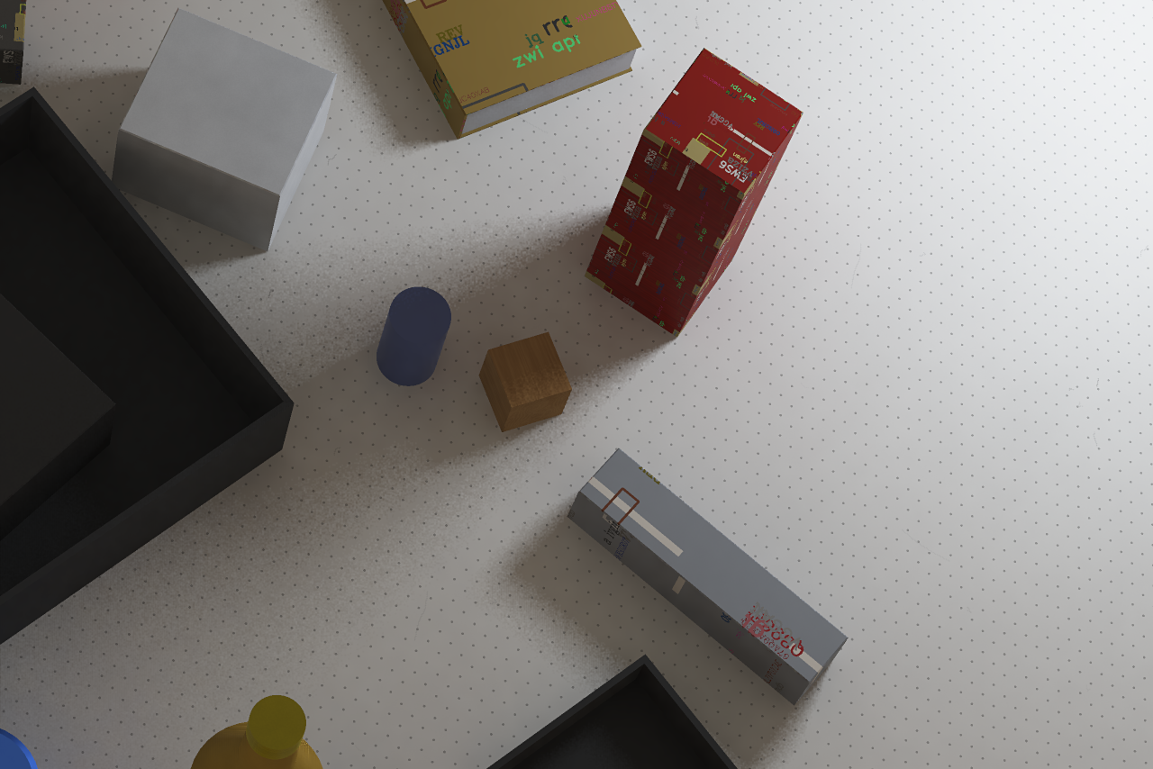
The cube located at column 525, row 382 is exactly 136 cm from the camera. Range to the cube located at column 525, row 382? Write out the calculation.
Depth ≈ 136.0 cm (from the question)
Answer: 136.0 cm
